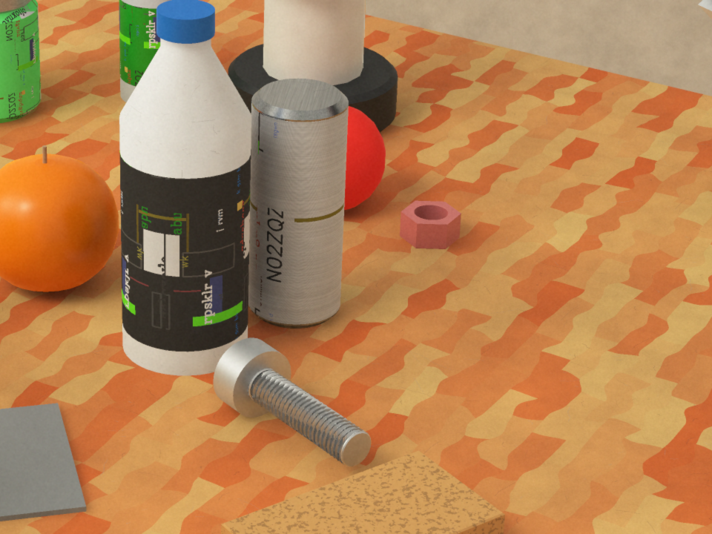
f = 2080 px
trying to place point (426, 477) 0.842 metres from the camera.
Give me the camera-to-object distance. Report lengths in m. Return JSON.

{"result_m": 1.01}

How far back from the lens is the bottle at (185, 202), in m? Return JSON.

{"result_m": 1.078}

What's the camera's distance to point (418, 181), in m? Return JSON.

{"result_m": 1.358}

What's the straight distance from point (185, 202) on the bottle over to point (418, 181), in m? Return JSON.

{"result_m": 0.309}

